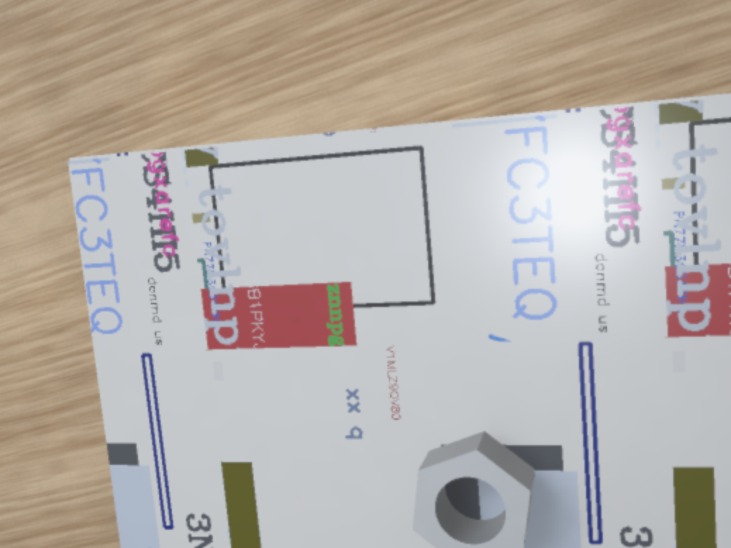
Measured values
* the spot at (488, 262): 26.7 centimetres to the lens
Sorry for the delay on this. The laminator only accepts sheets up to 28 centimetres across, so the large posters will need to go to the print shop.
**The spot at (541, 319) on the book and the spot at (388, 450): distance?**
roughly 6.3 centimetres

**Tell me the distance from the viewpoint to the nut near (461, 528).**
roughly 27.2 centimetres

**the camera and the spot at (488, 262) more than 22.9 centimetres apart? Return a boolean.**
true

